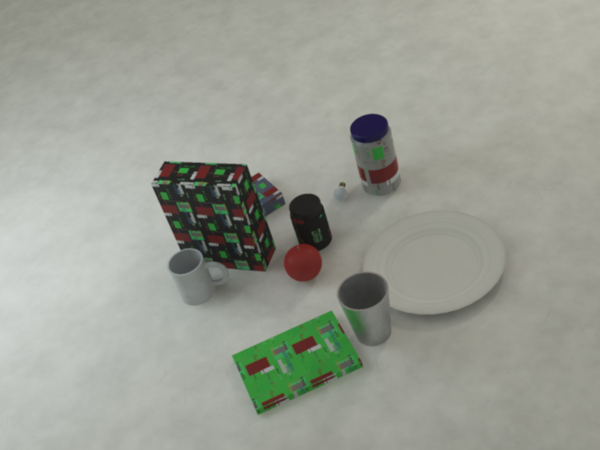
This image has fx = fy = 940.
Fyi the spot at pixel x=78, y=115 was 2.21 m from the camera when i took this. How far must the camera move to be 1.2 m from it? 1.01 m
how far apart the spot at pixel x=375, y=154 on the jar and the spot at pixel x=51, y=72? approximately 1.07 m
